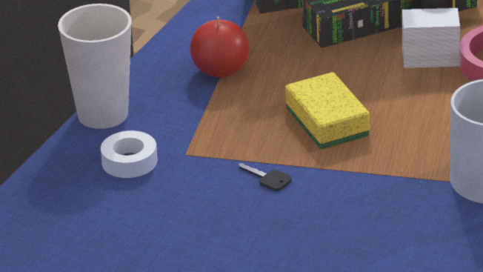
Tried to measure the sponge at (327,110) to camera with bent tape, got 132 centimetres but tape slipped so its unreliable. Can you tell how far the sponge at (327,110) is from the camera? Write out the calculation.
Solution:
Actual span ≈ 6.3 cm
Endpoints: (304, 129), (349, 91)
Span in the image = √((349 − 304)² + (129 − 91)²) = 59 px
Focal length ≈ 2230 px
Depth = focal length × actual span ÷ span in the image = 2230 × 6.3 ÷ 59 = 238.1 cm
